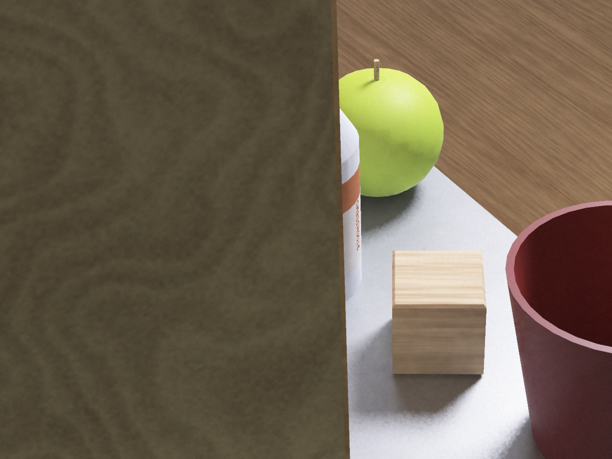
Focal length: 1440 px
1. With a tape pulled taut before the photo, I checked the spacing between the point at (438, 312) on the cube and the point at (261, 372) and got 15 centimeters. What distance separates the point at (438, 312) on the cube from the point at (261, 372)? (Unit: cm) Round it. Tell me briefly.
It comes to 15 centimeters.
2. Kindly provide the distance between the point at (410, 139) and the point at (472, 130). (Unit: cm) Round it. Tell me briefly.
Straight line: 140 centimeters.
